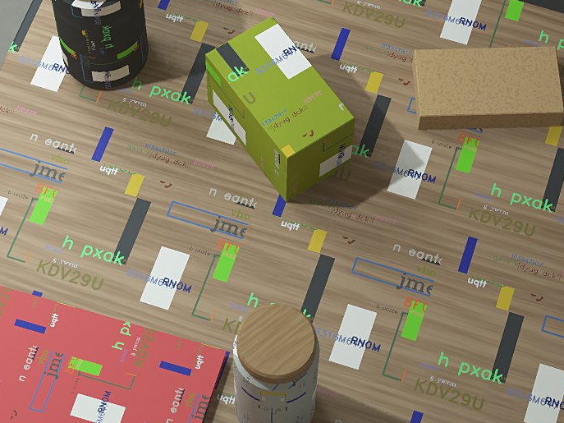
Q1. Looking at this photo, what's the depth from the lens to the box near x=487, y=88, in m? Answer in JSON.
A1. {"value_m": 1.5}

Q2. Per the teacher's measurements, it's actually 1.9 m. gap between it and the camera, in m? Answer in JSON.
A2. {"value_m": 1.9}

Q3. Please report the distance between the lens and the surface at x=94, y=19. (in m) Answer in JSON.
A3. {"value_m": 1.8}

